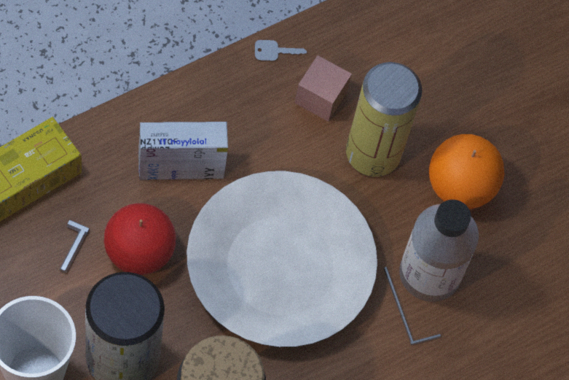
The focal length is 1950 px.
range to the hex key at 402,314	6 feet
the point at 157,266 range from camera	6 feet
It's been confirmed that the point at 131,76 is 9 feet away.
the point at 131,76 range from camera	9 feet
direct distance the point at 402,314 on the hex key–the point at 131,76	3 feet
